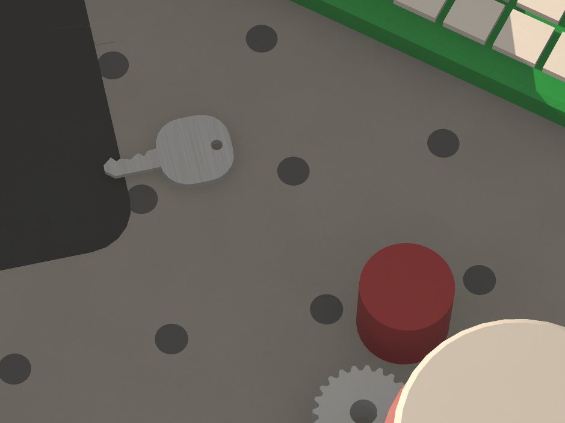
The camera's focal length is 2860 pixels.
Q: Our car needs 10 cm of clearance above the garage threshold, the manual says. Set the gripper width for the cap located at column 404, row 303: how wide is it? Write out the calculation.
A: Depth ≈ 92.3 cm
Endpoints: (358, 299), (452, 307)
Size in pixels = √((452 - 358)² + (307 - 299)²) = 94 px
Actual size = depth × size in pixels / focal length = 92.3 × 94 / 2860 = 3.0 cm
